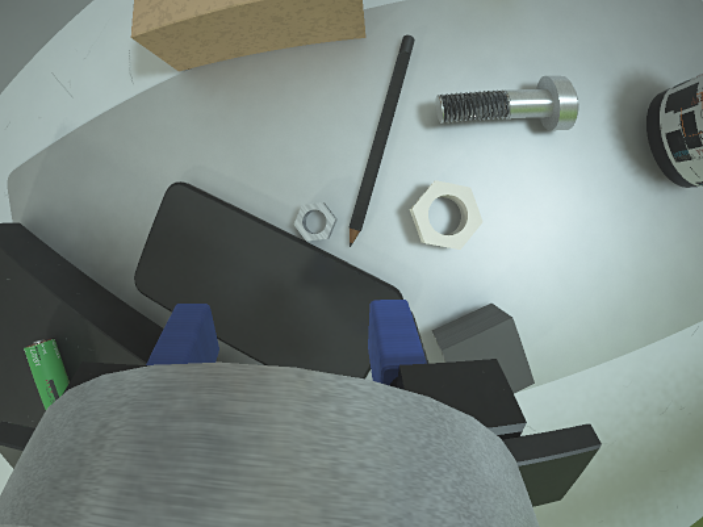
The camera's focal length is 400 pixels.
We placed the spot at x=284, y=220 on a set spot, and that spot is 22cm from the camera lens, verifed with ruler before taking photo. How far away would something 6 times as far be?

132cm

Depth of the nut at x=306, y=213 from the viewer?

21.1cm

